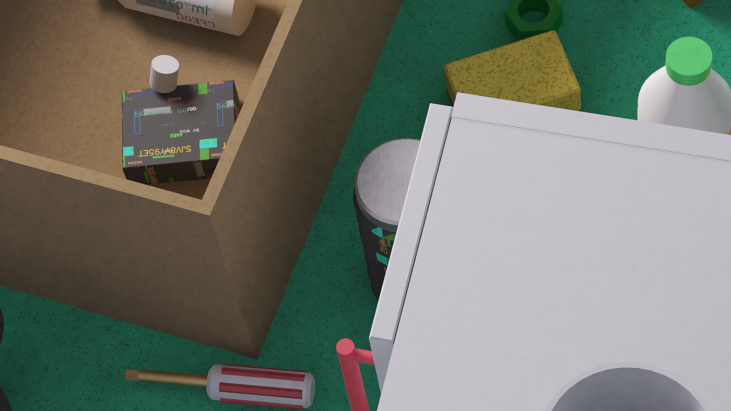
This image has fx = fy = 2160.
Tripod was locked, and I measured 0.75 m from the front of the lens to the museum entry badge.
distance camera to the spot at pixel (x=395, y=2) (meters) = 1.67
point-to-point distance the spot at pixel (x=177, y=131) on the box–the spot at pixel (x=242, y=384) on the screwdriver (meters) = 0.21
